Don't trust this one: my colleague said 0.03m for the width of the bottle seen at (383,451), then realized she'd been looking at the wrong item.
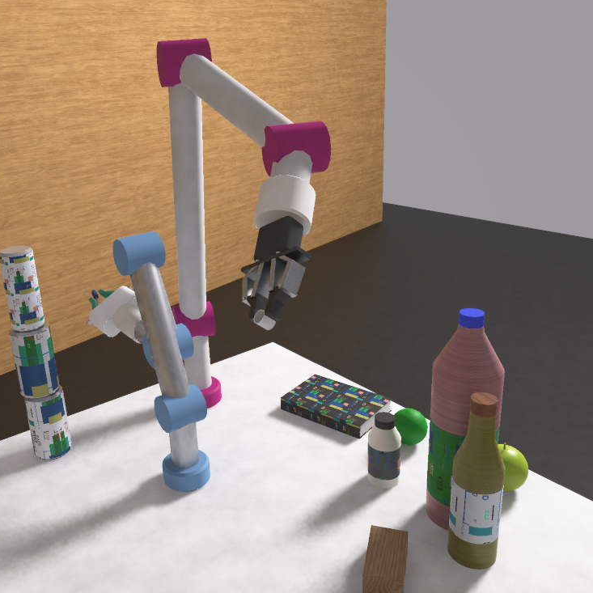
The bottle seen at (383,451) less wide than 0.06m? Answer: Yep.
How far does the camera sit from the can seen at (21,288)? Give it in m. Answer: 0.99m or so.
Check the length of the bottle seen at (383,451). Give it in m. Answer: Looks like 0.12m.
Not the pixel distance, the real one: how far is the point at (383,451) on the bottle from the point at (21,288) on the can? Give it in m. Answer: About 0.61m apart.
